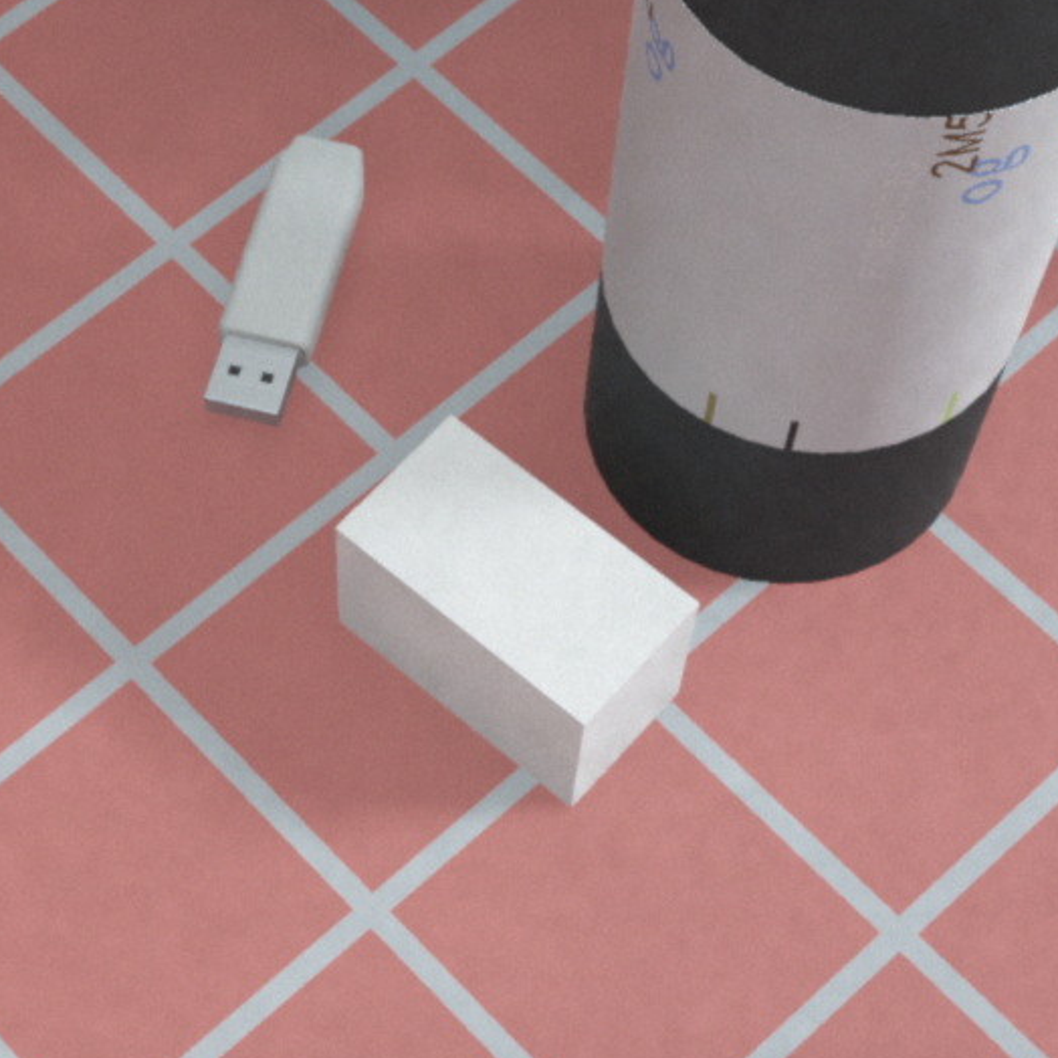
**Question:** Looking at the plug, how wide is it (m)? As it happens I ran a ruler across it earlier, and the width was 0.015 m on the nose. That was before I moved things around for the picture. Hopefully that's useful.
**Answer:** 0.015 m

